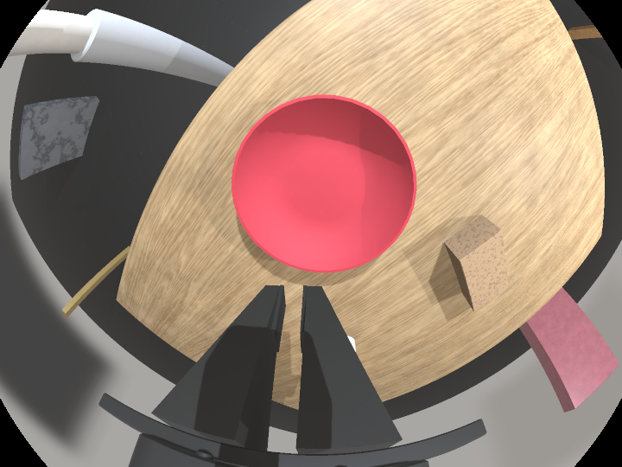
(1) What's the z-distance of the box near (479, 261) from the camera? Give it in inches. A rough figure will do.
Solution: 8 inches
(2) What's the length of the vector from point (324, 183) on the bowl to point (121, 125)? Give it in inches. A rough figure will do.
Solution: 64 inches
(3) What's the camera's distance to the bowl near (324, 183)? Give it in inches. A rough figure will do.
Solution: 8 inches
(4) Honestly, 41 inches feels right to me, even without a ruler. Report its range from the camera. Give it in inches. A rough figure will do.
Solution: 8 inches
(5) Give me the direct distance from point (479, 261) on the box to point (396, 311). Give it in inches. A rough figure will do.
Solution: 6 inches
